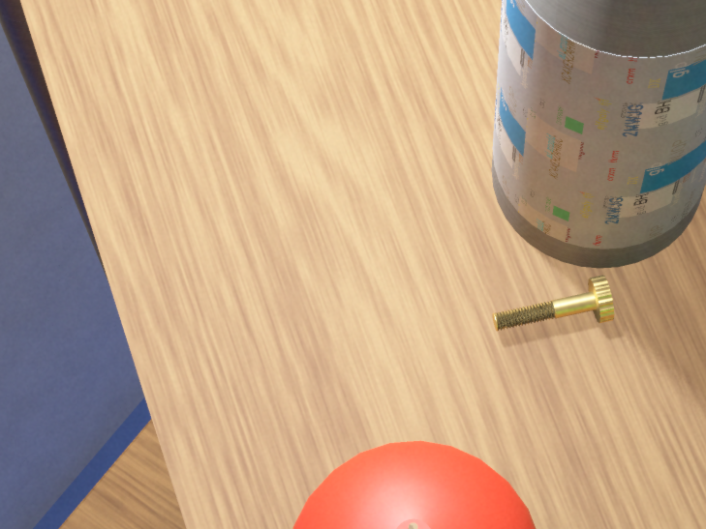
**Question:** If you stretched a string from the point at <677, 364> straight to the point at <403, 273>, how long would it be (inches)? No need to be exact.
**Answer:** approximately 4 inches

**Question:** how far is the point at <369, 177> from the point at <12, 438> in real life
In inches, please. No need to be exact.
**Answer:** approximately 55 inches

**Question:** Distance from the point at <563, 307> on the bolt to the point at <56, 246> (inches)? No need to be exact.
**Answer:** approximately 49 inches

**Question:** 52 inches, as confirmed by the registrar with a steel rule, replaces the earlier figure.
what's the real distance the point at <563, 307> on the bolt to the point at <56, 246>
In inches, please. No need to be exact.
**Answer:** 52 inches

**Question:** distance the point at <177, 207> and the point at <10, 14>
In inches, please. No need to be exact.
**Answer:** approximately 5 inches

